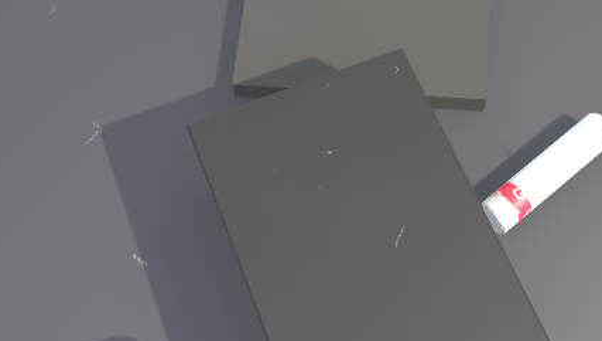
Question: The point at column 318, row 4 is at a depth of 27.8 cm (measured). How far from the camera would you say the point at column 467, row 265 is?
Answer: about 20.7 cm

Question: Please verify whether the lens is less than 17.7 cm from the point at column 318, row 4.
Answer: no

